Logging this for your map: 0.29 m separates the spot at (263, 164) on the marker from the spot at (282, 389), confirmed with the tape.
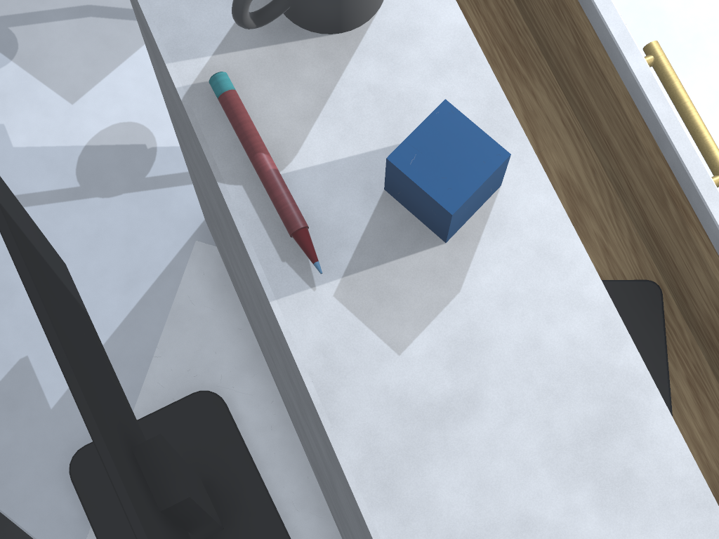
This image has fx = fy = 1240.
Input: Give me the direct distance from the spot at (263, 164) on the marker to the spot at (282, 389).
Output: 0.29 m
